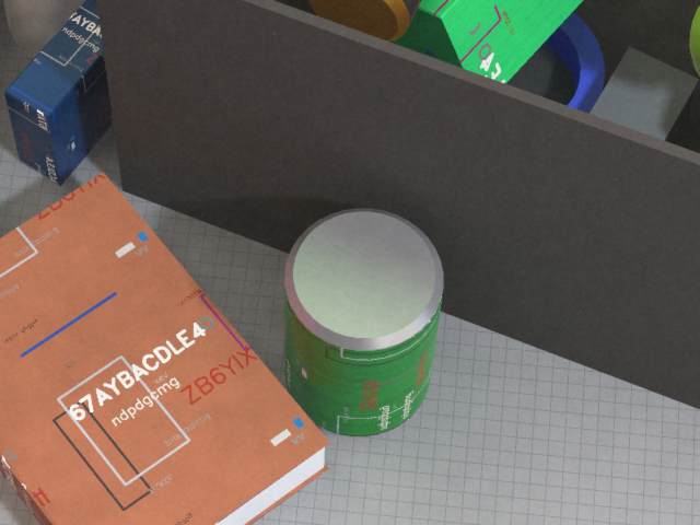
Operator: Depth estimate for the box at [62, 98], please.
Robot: It's 110 cm away.
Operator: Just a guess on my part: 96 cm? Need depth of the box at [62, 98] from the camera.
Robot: It's about 110 cm away.
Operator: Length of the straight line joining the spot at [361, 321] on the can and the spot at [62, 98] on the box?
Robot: The distance is about 21 cm.
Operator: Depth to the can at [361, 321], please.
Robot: Somewhere near 100 cm.
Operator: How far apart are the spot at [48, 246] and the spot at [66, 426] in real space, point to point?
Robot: About 10 cm apart.
